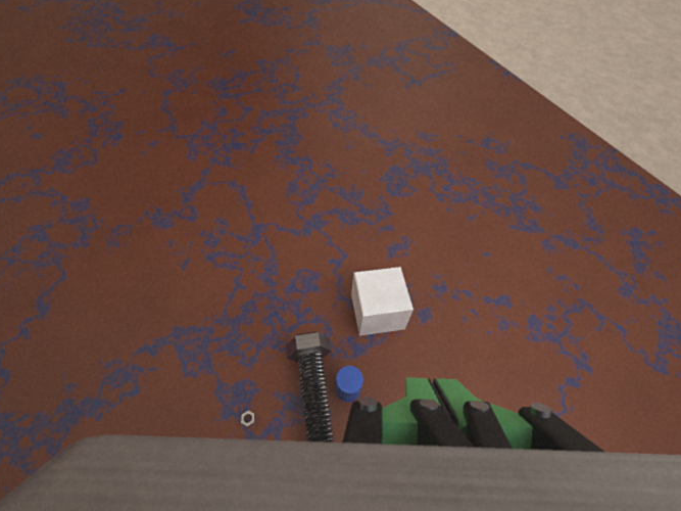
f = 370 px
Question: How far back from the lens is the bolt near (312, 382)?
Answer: 28 cm

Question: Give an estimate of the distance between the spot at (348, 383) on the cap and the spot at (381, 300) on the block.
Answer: 7 cm

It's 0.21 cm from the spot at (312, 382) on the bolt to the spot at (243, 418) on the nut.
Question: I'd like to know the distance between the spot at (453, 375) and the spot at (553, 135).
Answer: 37 cm

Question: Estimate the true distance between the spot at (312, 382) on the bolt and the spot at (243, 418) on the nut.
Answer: Roughly 6 cm. The 0.21 cm figure must have the wrong number or unit.

